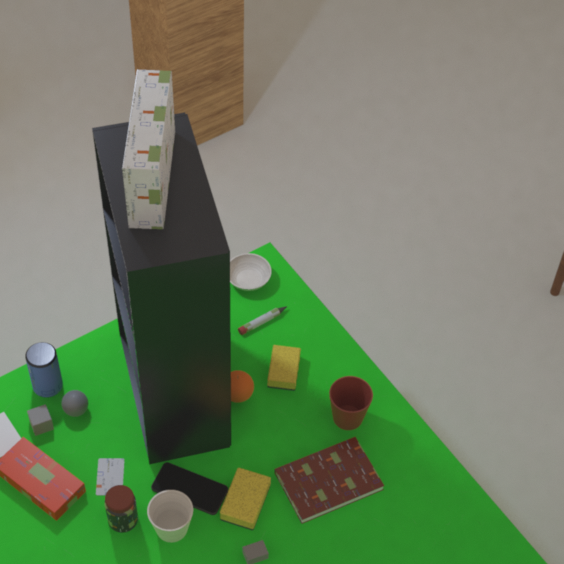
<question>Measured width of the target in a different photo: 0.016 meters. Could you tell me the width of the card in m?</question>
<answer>0.05 meters</answer>
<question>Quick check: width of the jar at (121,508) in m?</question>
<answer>0.06 meters</answer>
